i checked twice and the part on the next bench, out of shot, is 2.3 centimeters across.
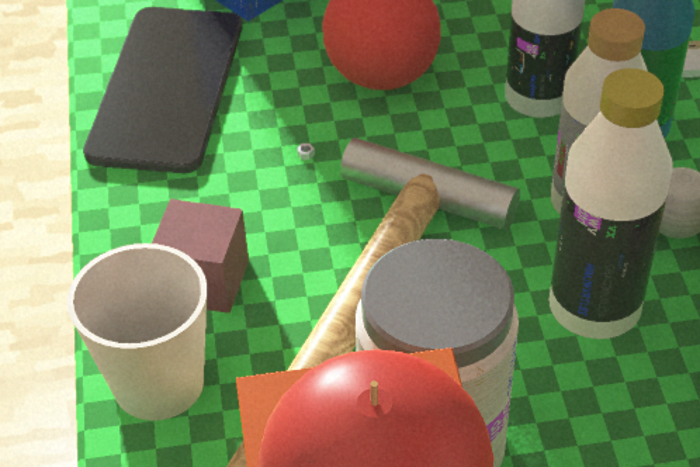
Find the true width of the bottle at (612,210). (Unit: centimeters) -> ~5.3 centimeters.
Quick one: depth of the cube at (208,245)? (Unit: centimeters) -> ~74.3 centimeters.
